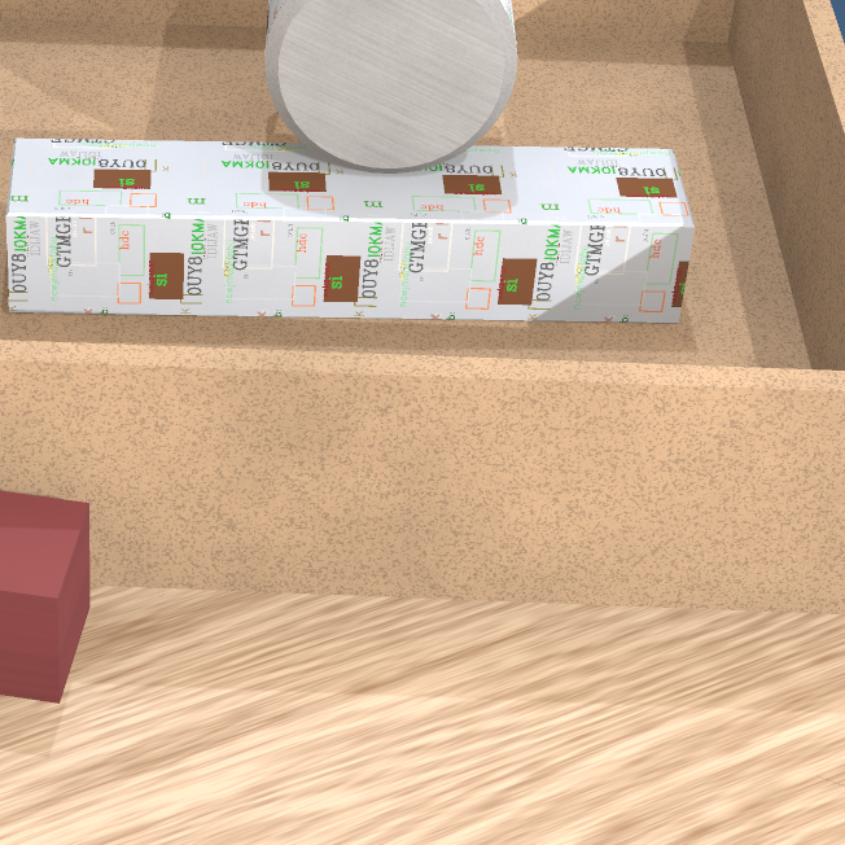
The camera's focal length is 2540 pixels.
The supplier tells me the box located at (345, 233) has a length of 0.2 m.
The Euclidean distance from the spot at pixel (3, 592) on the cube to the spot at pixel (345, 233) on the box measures 0.18 m.
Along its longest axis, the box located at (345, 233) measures 0.2 m.
